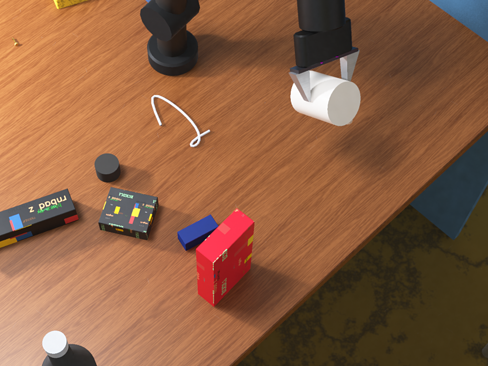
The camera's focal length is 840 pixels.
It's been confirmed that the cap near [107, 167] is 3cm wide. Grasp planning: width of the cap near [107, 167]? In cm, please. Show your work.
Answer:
Real span = 3.0 cm, as given
There's nothing to calculate: the width is 3.0 cm.
